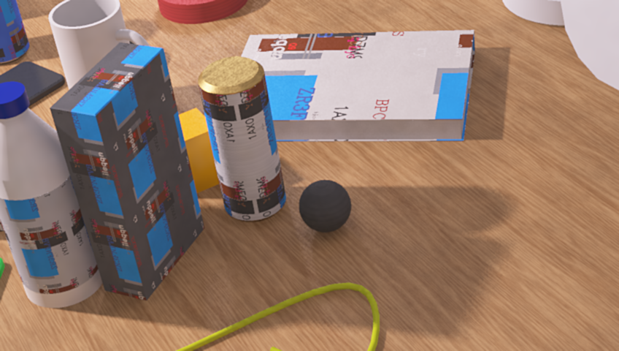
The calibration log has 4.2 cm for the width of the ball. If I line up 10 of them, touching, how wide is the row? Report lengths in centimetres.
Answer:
42 cm.
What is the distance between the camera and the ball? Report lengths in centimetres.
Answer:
About 96.2 cm.
